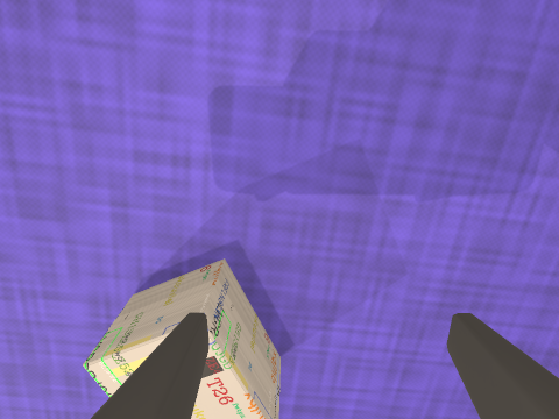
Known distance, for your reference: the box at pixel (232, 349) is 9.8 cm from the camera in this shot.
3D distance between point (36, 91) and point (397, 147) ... 10.6 cm.
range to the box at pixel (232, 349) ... 9.8 cm.
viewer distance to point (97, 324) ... 13.1 cm.
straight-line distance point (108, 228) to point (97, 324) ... 4 cm.
